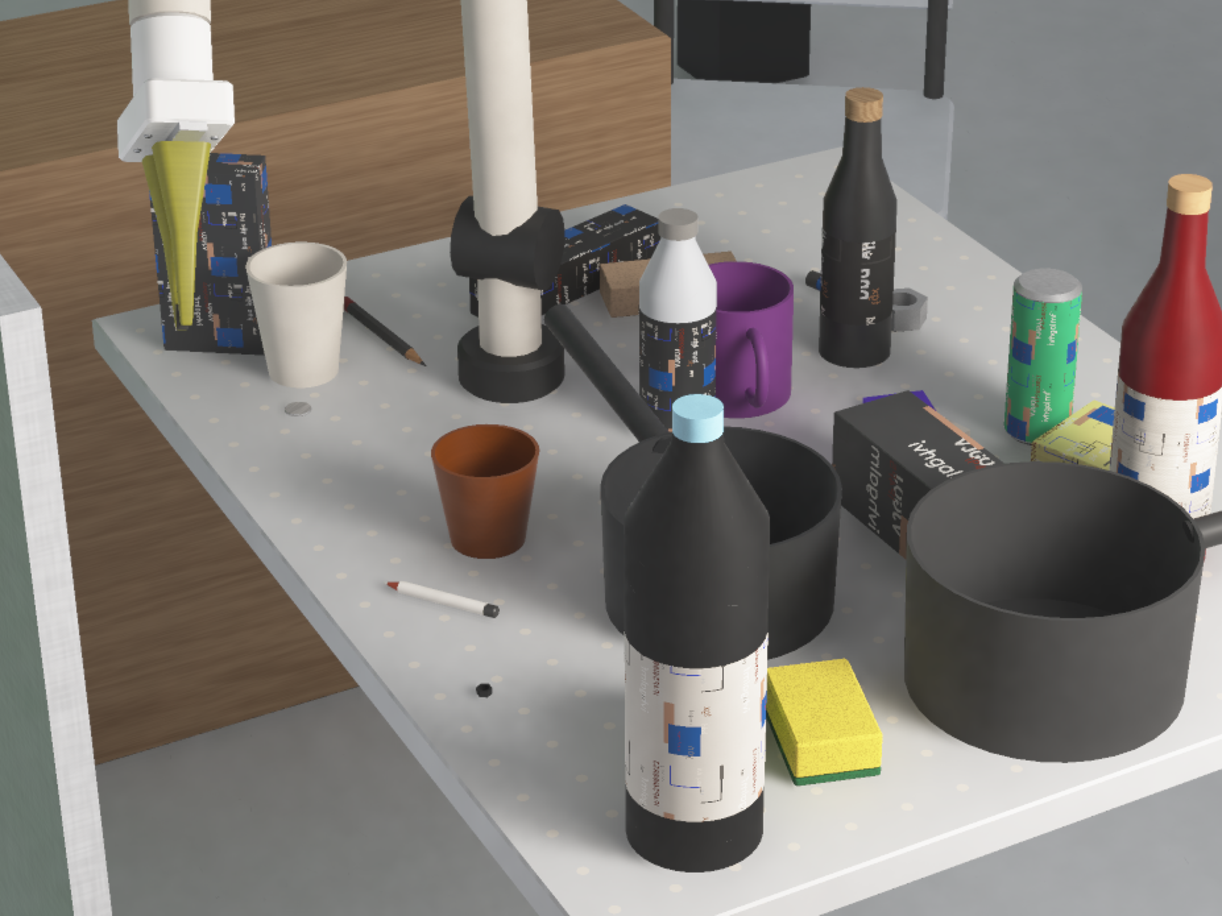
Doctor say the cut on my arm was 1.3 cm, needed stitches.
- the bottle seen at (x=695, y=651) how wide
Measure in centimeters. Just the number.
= 9
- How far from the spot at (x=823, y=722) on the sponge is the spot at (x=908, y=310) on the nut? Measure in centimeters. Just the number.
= 61
